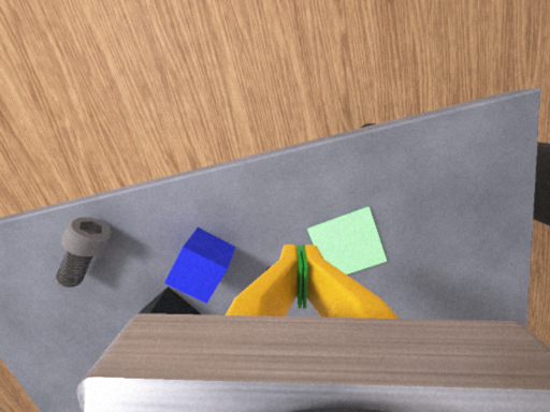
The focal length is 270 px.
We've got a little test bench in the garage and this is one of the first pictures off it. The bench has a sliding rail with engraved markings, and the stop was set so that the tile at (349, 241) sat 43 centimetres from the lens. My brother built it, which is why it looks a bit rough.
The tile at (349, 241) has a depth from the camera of 43 centimetres.
